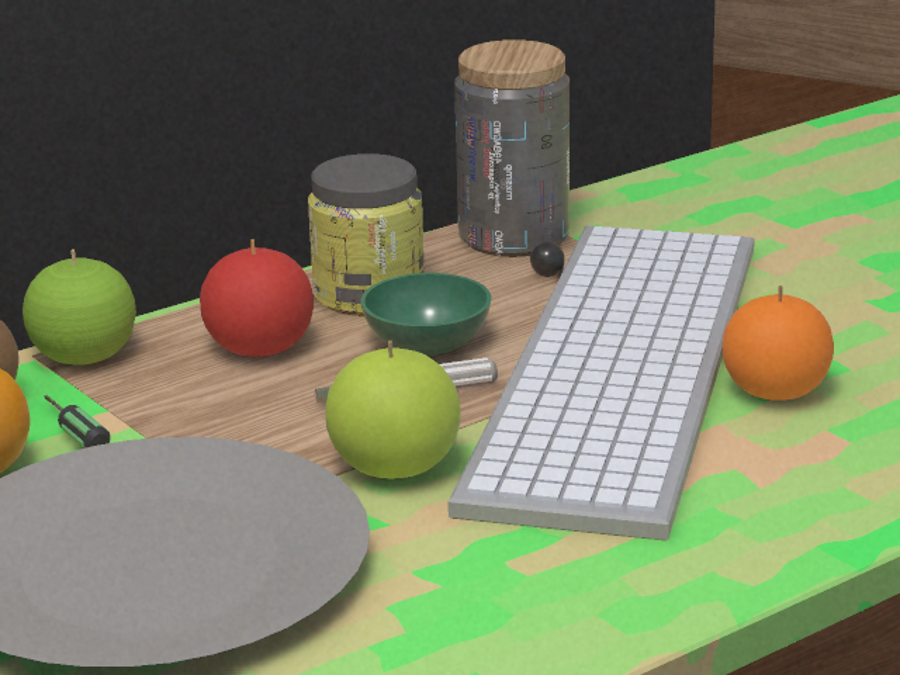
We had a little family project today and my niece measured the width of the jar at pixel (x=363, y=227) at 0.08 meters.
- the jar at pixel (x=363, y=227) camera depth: 1.47 meters.
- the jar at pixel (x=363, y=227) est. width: 0.08 meters.
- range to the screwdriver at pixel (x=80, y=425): 1.32 meters.
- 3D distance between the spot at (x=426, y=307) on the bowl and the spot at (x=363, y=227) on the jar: 0.07 meters.
